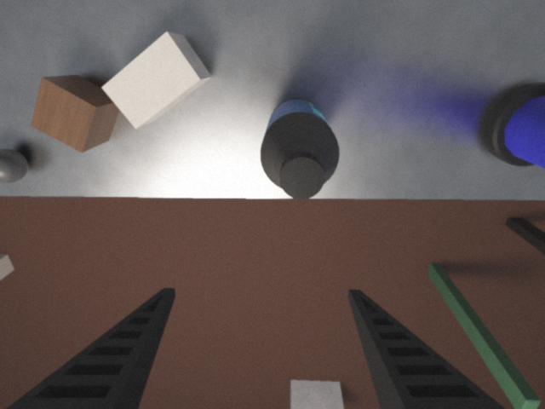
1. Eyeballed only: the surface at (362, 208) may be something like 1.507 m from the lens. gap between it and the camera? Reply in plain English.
The scene depth at the surface at (362, 208) is 1.267 m.
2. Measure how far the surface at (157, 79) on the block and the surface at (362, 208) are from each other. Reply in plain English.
As the crow flies, the surface at (157, 79) on the block to the surface at (362, 208) is 1.093 m.
